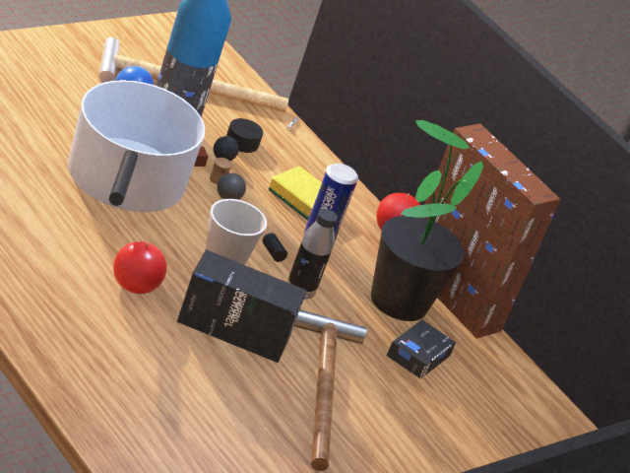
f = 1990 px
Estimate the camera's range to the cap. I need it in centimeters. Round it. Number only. 336
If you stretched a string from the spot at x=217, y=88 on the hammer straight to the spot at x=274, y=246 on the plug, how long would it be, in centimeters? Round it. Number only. 44
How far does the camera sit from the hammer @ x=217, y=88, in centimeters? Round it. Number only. 347
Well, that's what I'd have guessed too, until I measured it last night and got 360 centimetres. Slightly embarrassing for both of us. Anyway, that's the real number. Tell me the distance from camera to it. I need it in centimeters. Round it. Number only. 360
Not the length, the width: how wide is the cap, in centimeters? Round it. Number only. 6
